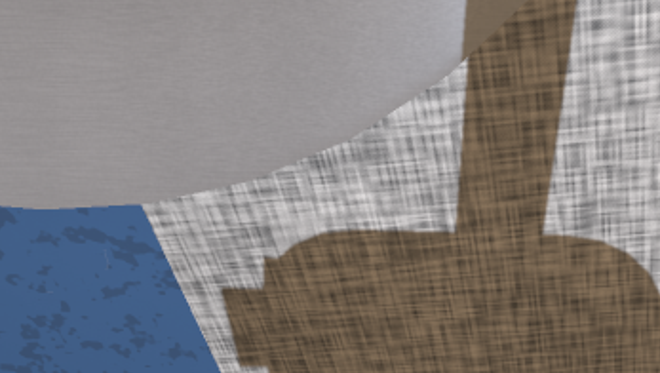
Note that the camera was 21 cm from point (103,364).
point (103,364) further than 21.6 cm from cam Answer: Nope
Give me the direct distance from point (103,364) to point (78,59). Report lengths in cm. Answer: Approximately 9.6 cm
